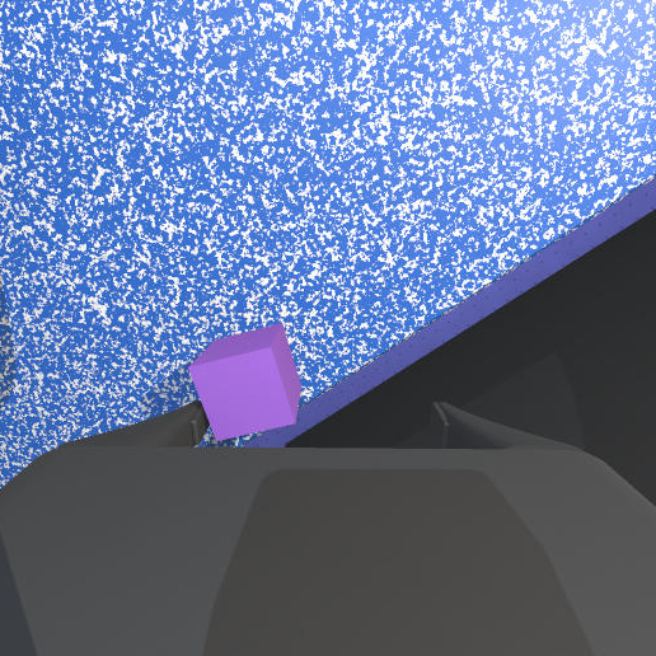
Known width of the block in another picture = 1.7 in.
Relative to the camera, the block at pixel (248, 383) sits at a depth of 5 in.
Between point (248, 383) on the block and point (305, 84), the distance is 4.3 in.
